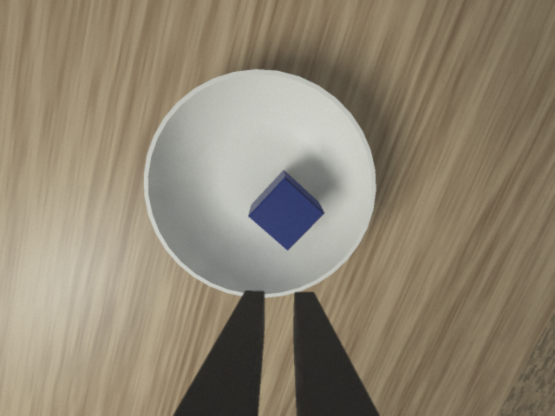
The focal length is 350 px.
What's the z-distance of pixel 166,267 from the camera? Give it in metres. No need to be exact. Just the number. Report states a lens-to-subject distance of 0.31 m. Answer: 0.31
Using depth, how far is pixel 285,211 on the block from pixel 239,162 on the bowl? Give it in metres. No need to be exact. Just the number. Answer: 0.06
